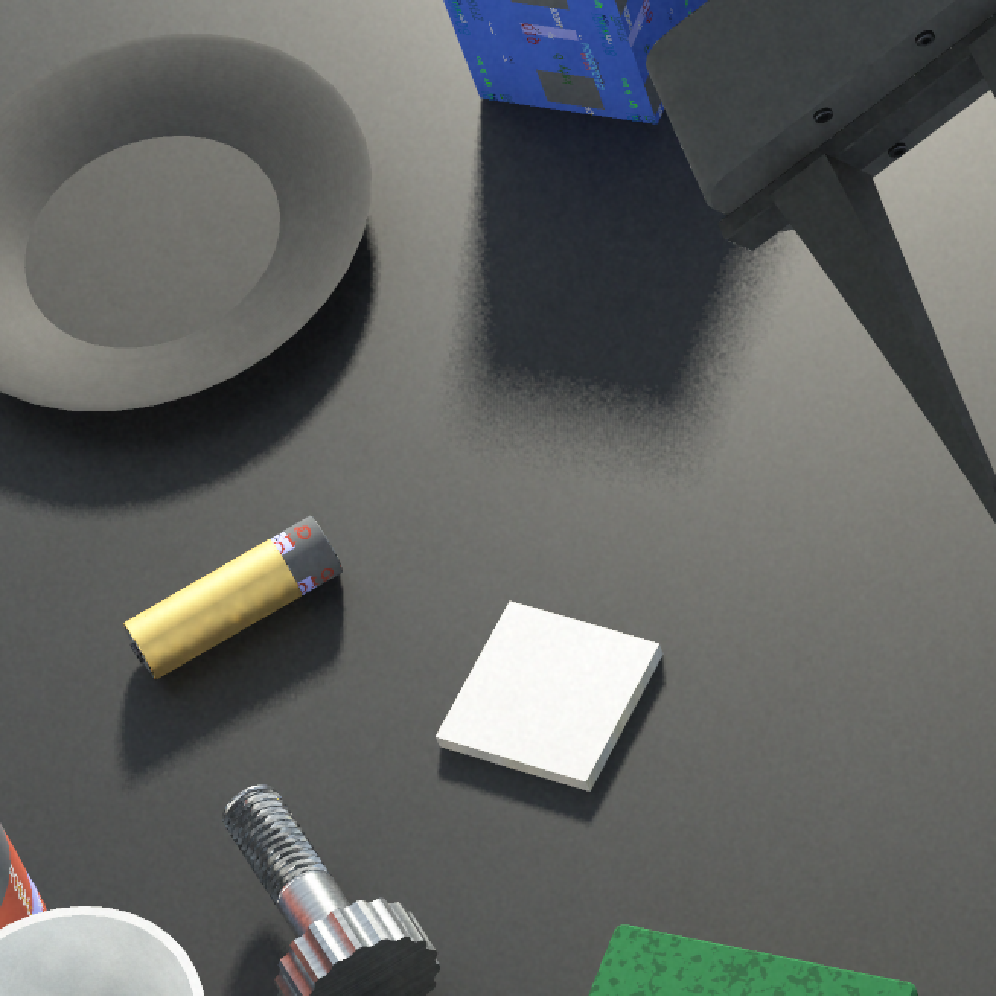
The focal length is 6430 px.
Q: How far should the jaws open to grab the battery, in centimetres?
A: 2 centimetres
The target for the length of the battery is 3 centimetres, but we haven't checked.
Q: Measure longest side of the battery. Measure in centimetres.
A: 7 centimetres
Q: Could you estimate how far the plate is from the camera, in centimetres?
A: 218 centimetres
